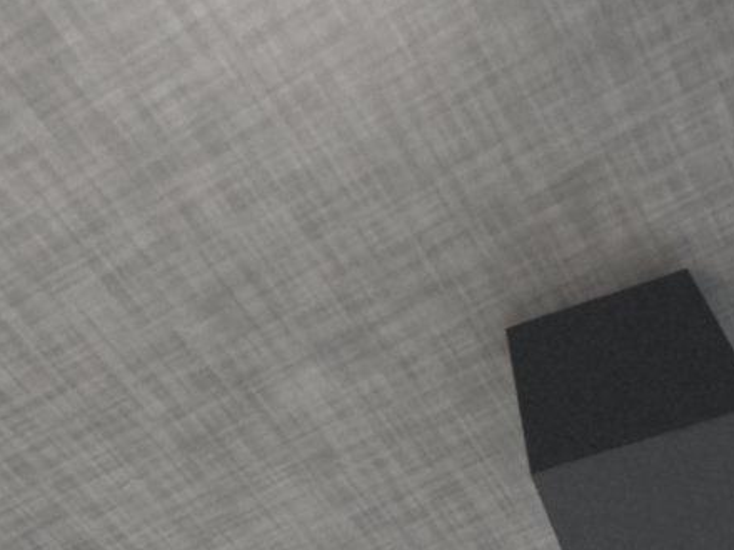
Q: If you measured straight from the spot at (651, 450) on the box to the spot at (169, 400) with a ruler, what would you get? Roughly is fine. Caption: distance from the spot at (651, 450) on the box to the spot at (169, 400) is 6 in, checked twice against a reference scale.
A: 6 in
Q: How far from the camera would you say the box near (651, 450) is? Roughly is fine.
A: 8 in
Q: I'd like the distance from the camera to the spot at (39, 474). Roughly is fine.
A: 12 in
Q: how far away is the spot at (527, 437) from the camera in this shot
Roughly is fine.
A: 9 in
